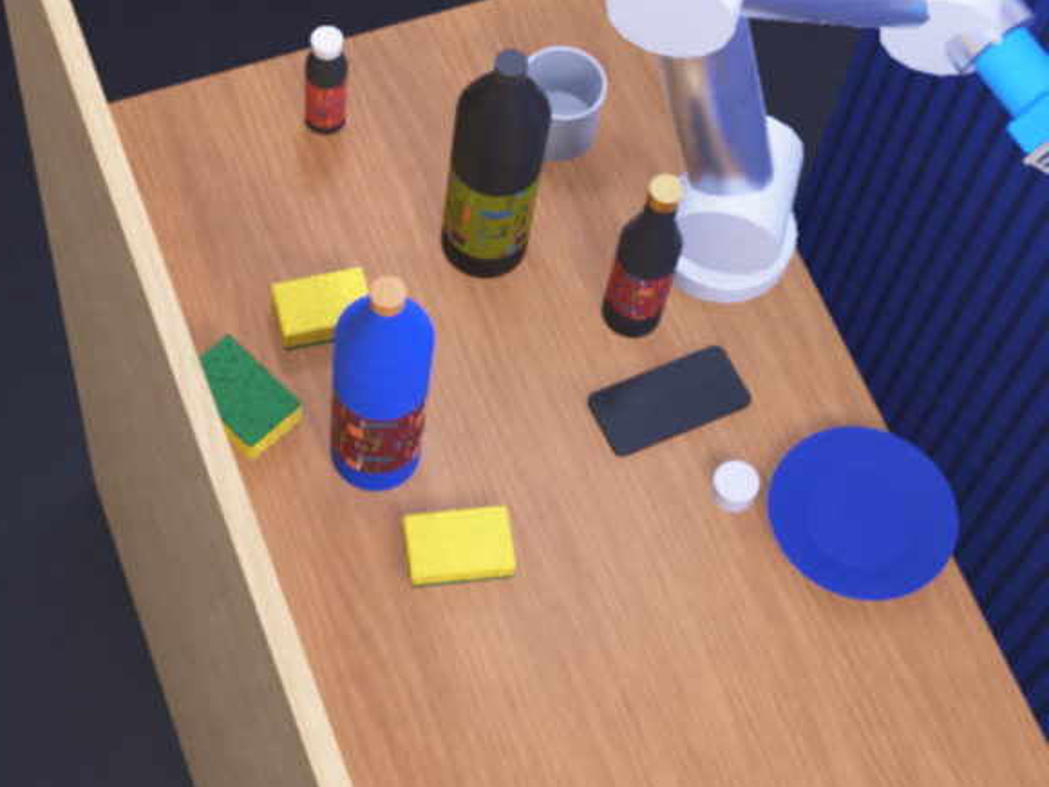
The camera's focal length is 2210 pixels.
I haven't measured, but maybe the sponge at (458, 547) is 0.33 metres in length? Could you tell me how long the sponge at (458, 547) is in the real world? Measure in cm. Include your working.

Distance ≈ 205.7 cm
Edge pixels: (405, 552), (511, 541)
Span in the image = √((511 - 405)² + (552 - 541)²) = 107 px
Real span = distance × span in the image / focal length = 205.7 × 107 / 2210 = 10.0 cm
